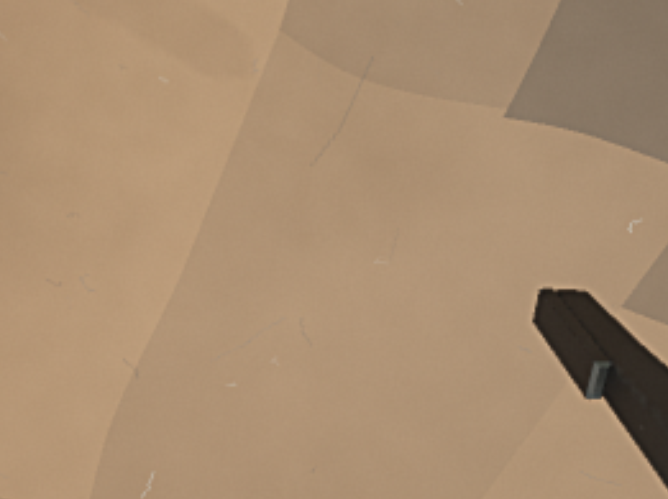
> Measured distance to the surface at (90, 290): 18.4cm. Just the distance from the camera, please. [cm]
18.4
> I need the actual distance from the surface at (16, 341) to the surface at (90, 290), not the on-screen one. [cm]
2.8
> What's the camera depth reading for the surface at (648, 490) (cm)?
26.6
